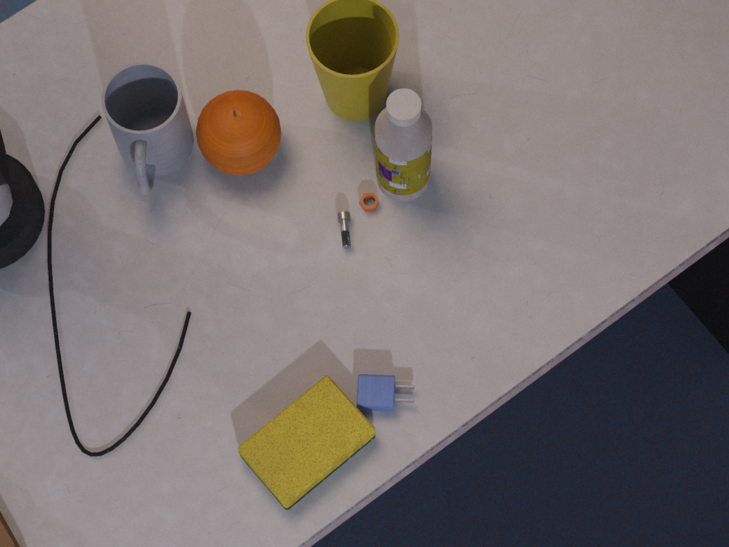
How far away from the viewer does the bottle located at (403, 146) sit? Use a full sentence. Along the camera's viewing axis, the bottle located at (403, 146) is 5 ft out.
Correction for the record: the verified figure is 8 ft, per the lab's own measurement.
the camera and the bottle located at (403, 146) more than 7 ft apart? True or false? True.
